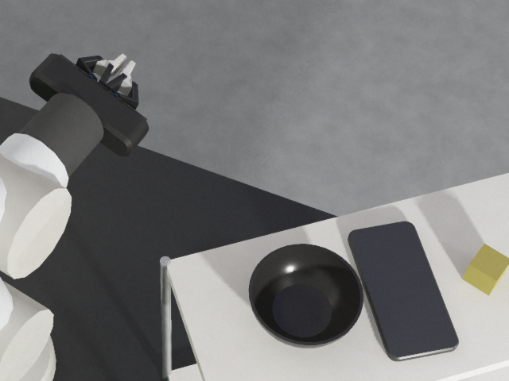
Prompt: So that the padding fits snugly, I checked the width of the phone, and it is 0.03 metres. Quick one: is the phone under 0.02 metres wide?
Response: No

